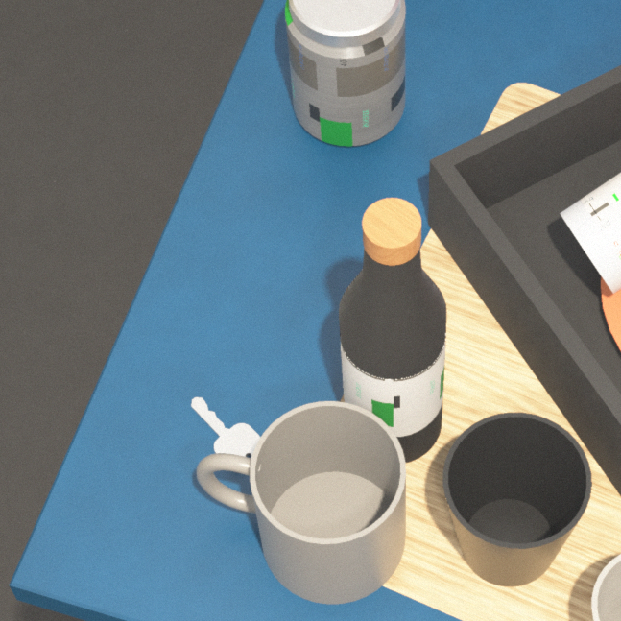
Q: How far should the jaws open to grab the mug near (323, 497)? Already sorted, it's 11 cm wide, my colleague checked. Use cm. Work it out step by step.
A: Real span = 11.0 cm, as given
So the width is 11.0 cm.
